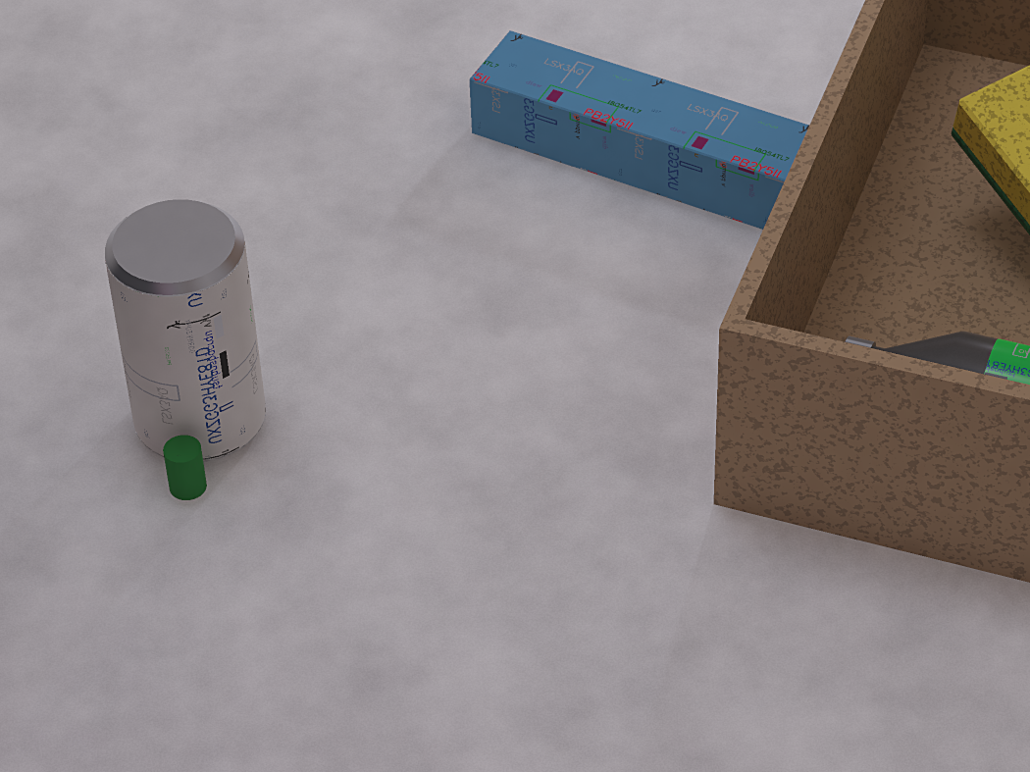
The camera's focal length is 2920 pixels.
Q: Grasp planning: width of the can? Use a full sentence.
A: Edge to edge, the can spans 0.06 m.
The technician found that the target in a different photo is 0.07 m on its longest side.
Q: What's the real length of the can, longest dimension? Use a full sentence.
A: Along its longest axis, the can measures 0.12 m.
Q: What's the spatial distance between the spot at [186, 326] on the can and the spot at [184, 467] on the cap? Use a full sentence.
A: The segment joining the spot at [186, 326] on the can and the spot at [184, 467] on the cap has a length of 0.08 m.
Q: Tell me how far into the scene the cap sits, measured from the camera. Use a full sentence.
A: The range from the camera to the cap is 1.41 m.
